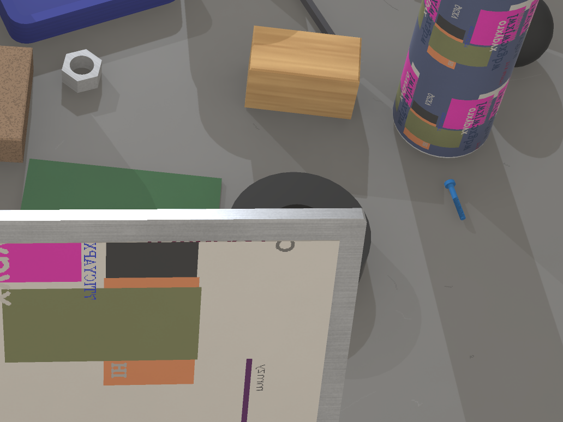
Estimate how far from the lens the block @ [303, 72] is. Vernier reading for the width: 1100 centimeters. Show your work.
1100 centimeters can't be right, so I'll go by the picture.
True size ≈ 5.8 cm
Endpoints: (248, 66), (359, 79)
Apparent size = √((359 - 248)² + (79 - 66)²) = 112 px
Focal length ≈ 1510 px
Depth = focal length · true size / apparent size = 1510 · 5.8 / 112 = 78.2 cm
